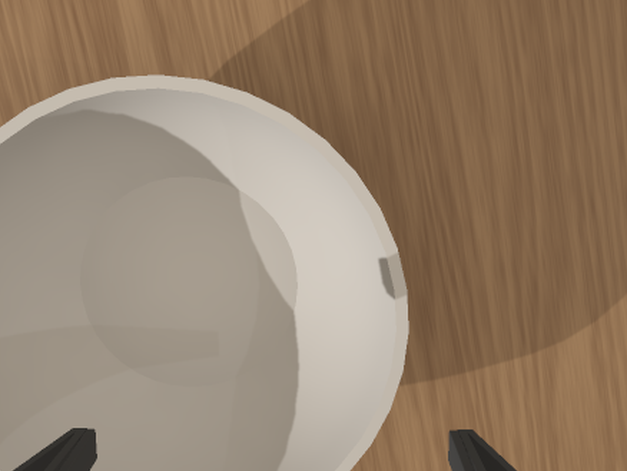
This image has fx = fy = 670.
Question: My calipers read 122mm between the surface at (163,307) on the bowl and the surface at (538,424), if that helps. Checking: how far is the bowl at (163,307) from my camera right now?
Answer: 199mm

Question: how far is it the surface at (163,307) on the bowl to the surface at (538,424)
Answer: 122mm

